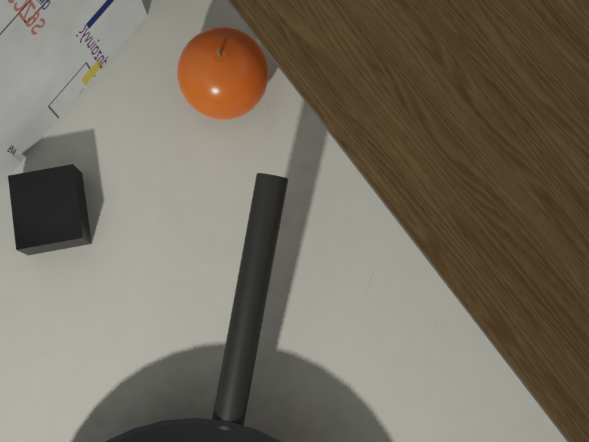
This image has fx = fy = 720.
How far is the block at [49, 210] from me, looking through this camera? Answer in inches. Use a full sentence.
The block at [49, 210] has a depth from the camera of 20.7 inches.

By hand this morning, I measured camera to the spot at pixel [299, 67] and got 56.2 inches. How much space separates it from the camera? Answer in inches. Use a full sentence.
In camera coordinates, the spot at pixel [299, 67] has a depth of 56.2 inches.

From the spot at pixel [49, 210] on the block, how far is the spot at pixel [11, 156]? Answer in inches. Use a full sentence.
Going straight from the spot at pixel [49, 210] on the block to the spot at pixel [11, 156] covers 2.2 inches.

